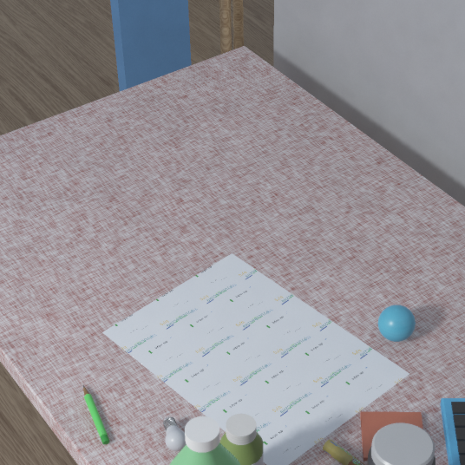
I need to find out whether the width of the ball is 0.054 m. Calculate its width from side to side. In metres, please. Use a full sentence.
The span of the ball from edge to edge is 0.041 m.

